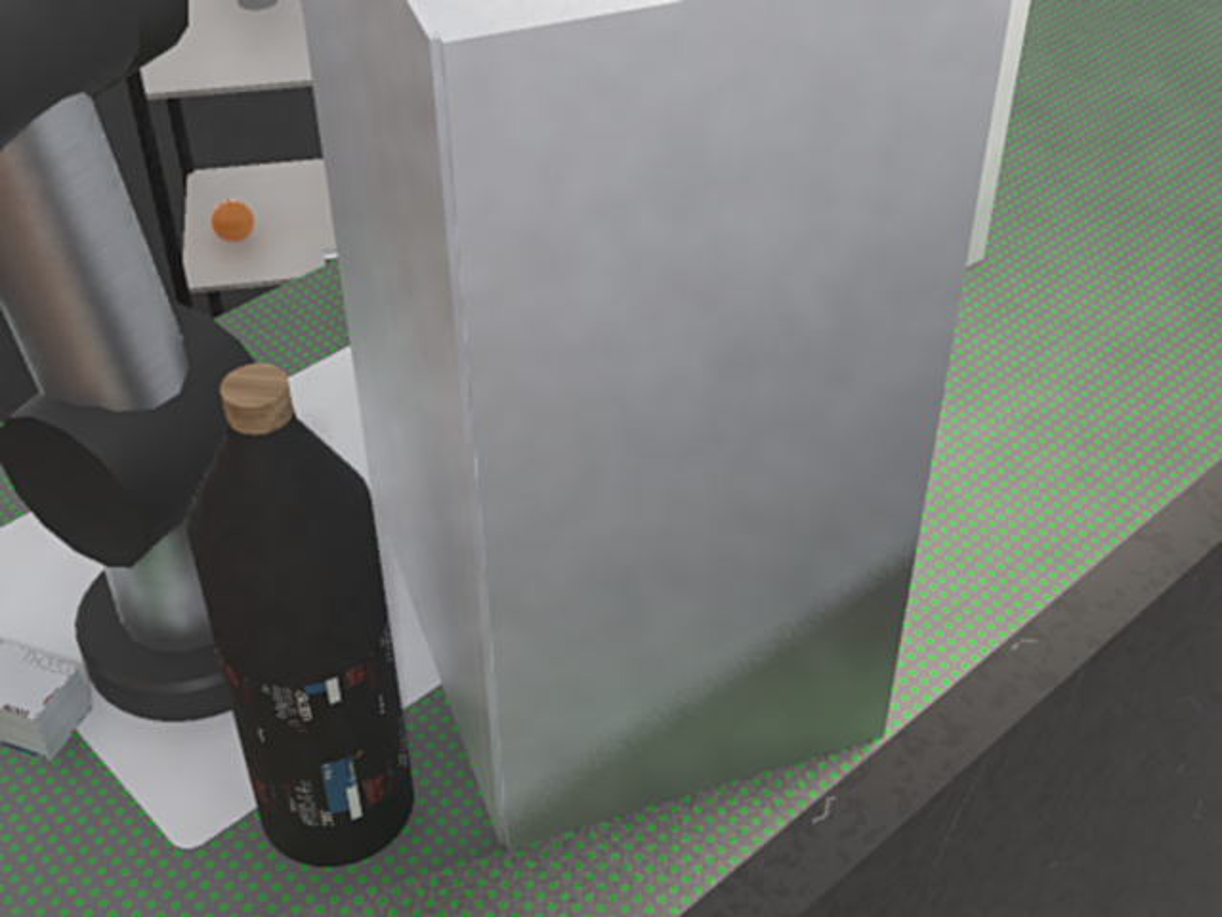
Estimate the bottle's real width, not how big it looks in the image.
about 8.4 cm
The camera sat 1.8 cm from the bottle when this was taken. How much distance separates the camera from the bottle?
Roughly 77.3 cm. The 1.8 cm figure must have the wrong number or unit.
